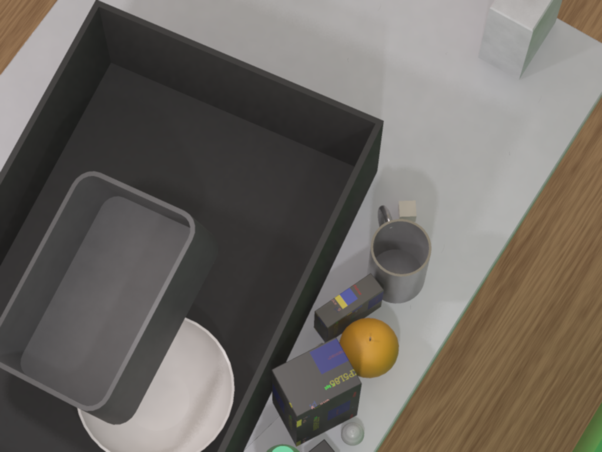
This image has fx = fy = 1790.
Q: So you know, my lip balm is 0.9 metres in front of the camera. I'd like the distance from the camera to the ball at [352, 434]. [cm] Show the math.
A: Real size ~ 2.9 cm
Endpoints: (341, 434), (364, 434)
Size in the image = 364 - 341 = 23 px
Depth = focal length * real size / size in the image = 1790 * 2.9 / 23 = 225.7 cm
